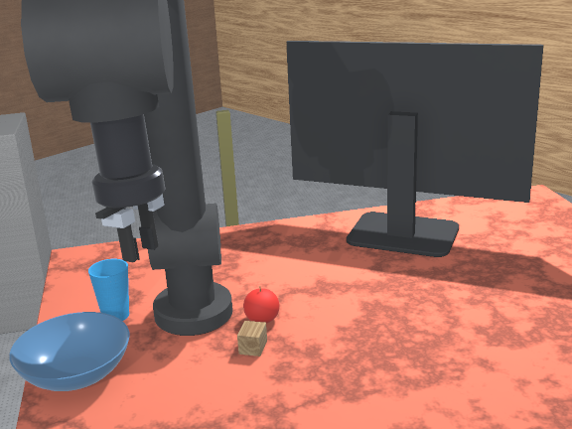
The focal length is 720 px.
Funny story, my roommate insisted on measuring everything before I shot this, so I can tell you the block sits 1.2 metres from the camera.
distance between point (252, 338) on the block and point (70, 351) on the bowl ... 0.323 metres
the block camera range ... 1.2 metres
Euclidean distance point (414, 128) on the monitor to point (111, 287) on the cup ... 0.681 metres
